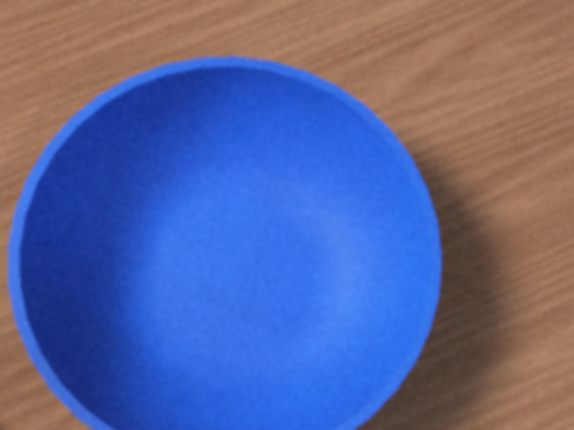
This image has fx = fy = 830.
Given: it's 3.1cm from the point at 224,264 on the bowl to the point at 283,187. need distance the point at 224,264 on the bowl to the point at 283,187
3.1cm
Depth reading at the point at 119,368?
24cm
